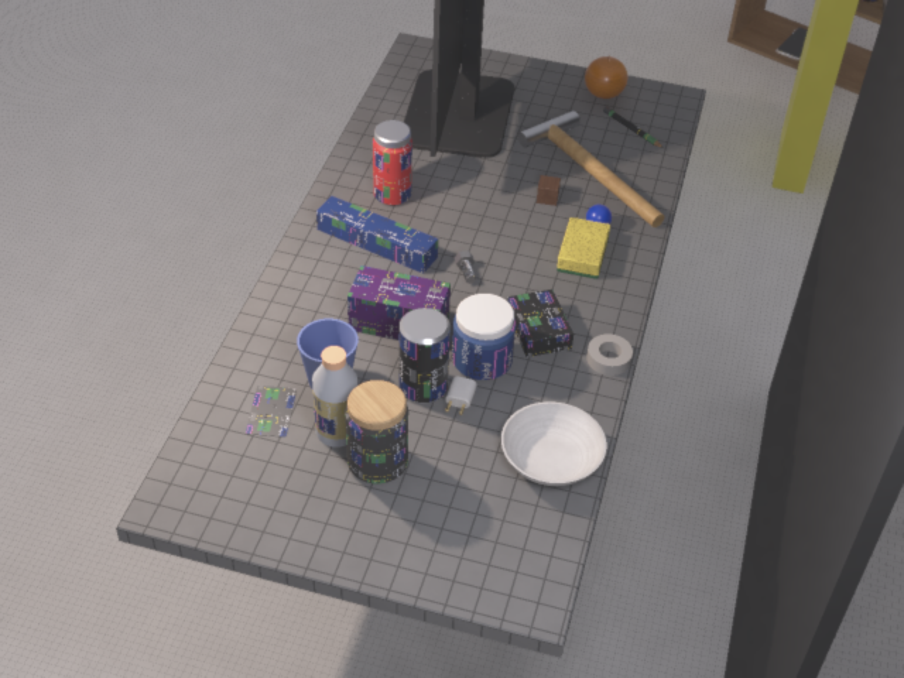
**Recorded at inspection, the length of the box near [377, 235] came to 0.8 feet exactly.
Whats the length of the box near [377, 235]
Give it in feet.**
0.8 feet.

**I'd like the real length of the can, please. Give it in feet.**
Approximately 0.5 feet.

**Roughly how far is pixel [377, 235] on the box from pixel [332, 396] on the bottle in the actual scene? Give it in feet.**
Approximately 1.6 feet.

